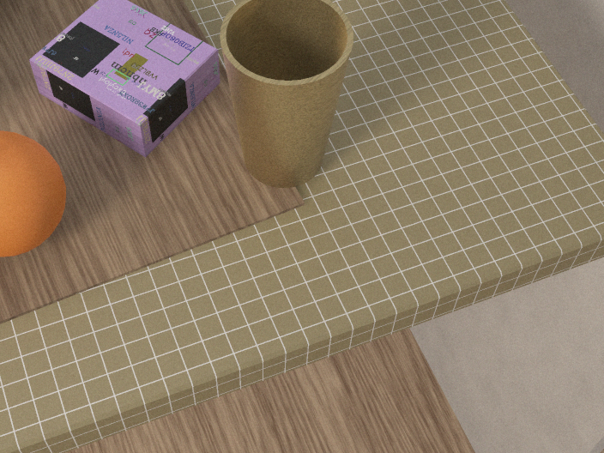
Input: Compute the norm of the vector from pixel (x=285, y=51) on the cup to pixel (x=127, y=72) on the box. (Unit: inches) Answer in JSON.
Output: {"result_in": 3.7}
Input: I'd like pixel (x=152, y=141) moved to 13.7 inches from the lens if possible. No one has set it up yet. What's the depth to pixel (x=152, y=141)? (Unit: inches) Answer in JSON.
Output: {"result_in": 21.1}
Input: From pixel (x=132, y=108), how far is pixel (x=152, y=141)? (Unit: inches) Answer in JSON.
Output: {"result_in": 1}
